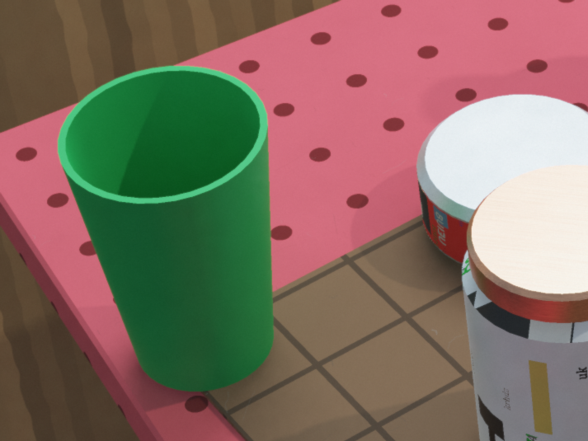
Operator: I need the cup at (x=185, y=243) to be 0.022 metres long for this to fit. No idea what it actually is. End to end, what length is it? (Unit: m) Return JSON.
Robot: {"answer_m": 0.132}
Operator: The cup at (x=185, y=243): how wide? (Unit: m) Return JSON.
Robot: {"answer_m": 0.071}
